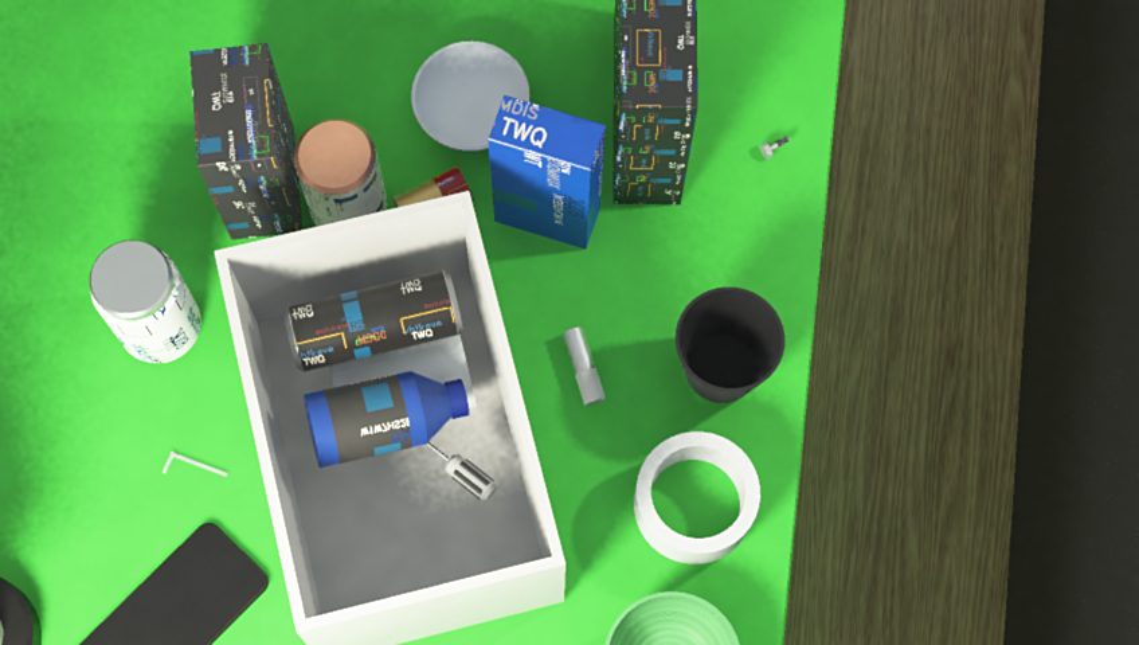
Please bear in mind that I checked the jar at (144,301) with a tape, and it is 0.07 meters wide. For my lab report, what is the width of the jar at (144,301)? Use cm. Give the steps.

Physical size ≈ 7.0 cm (given)
So the width is 7.0 cm.
